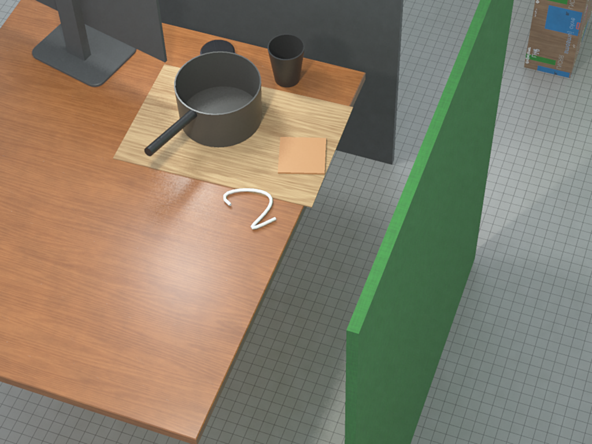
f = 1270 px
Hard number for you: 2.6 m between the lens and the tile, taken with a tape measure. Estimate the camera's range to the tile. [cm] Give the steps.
Distance: about 260.0 cm (your figure)
So the depth is 260.0 cm.
